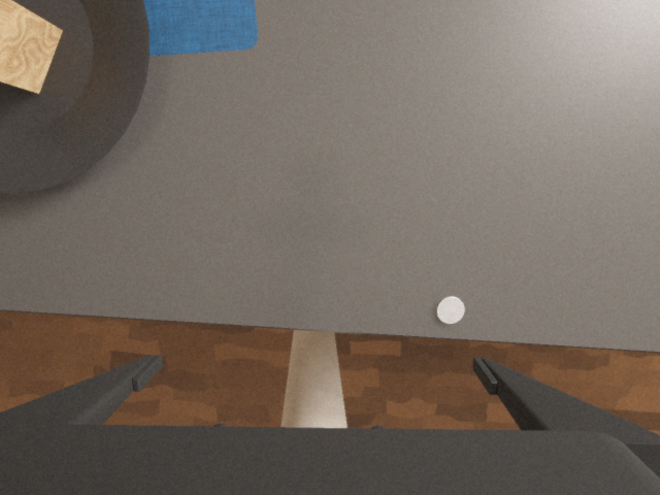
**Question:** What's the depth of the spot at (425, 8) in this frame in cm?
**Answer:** 29 cm

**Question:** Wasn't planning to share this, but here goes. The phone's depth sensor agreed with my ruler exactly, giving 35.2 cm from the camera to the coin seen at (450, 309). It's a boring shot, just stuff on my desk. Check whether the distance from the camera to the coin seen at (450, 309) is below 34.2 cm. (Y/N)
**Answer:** N

